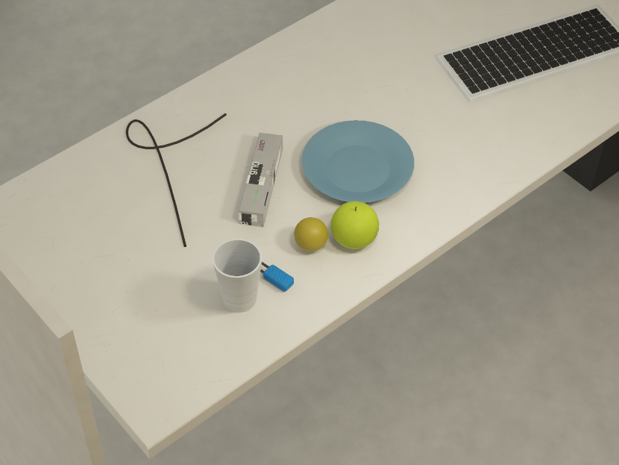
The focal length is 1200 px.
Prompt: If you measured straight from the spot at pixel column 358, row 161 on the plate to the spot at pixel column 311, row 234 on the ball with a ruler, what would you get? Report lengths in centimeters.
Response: 23cm or so.

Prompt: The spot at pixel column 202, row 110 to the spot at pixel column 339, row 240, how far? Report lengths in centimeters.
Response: My estimate is 42cm.

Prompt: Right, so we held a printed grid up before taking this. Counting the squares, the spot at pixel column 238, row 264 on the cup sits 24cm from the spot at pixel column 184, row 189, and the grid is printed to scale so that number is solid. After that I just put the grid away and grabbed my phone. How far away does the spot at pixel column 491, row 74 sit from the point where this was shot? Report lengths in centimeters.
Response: 230cm.

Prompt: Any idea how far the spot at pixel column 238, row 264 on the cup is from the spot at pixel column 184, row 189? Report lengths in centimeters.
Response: The stated value is 24cm.

